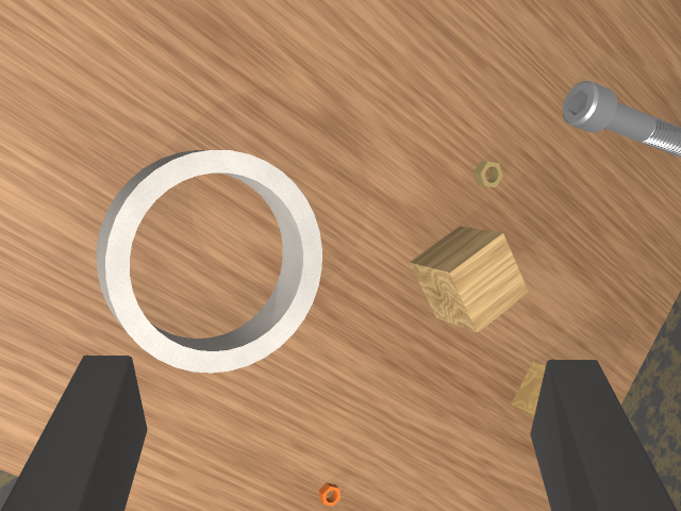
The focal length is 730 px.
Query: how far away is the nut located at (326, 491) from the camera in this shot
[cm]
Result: Roughly 36.5 cm from the viewpoint.
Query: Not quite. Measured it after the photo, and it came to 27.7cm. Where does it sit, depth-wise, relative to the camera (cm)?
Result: That's given as 27.7 cm.
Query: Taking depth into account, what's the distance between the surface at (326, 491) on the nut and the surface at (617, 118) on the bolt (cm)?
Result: It comes to 19.1 cm.
